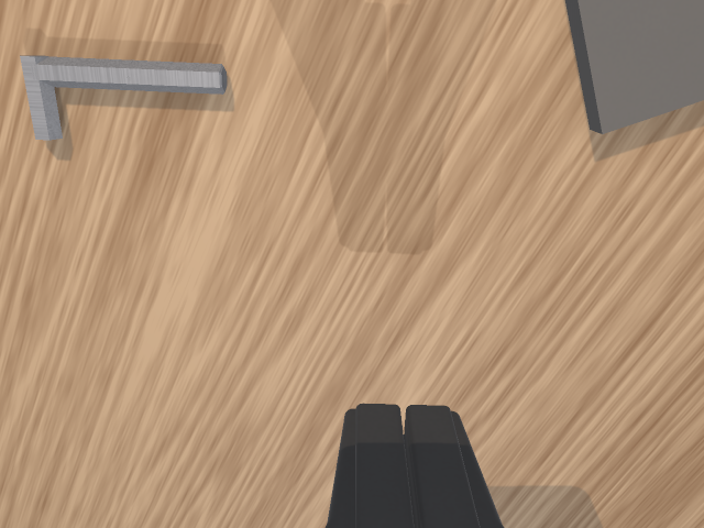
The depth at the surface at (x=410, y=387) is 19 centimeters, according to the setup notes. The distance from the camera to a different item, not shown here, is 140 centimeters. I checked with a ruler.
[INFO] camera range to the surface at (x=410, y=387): 19 centimeters
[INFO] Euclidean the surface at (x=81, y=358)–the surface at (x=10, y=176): 7 centimeters
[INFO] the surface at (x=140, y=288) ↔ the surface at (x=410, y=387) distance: 10 centimeters
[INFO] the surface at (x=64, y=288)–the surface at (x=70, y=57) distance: 7 centimeters
